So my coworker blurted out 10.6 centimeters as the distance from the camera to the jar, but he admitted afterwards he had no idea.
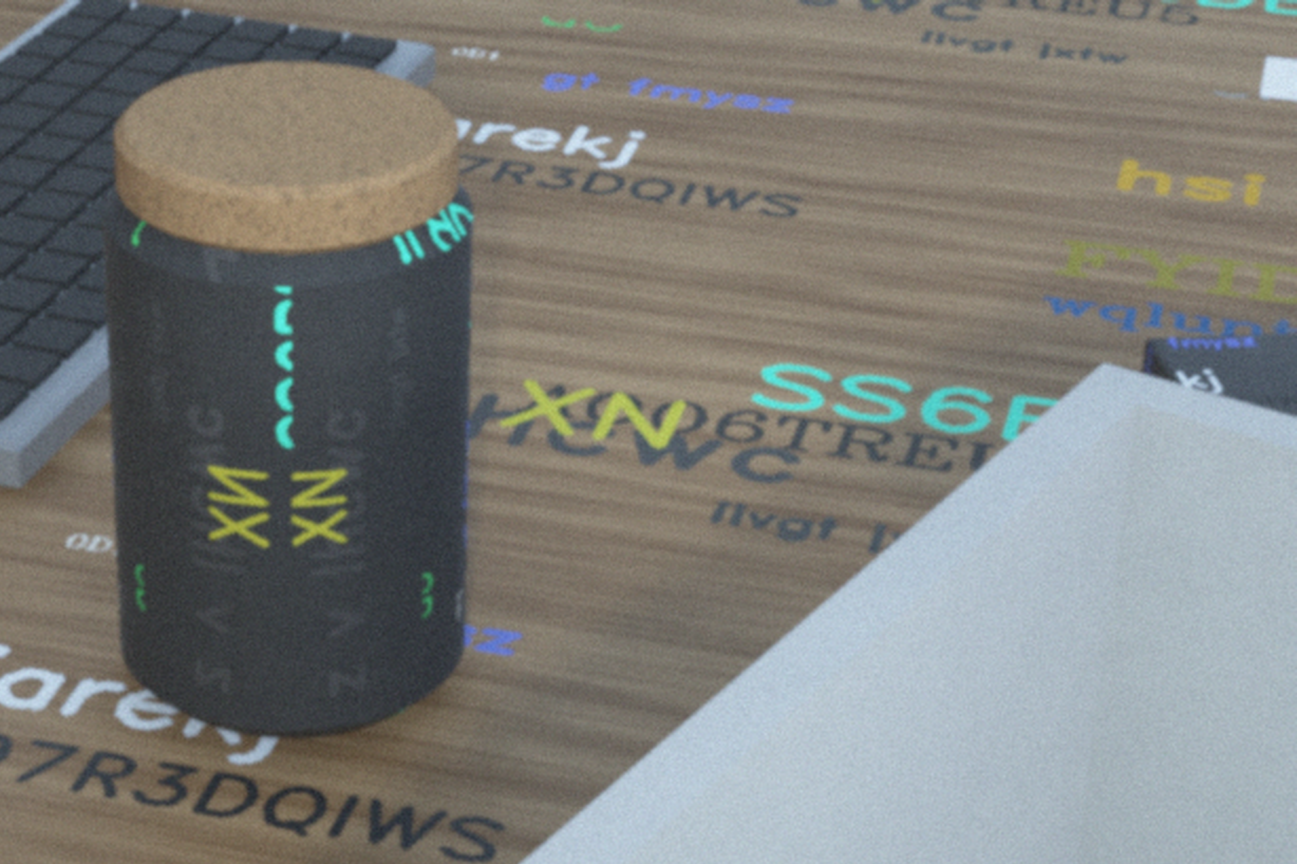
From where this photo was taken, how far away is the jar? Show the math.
True size ≈ 14.8 cm
Opposite edges: (287, 62), (287, 738)
Apparent size = 738 - 62 = 676 px
Focal length ≈ 3240 px
Depth = focal length · true size / apparent size = 3240 · 14.8 / 676 = 70.9 cm
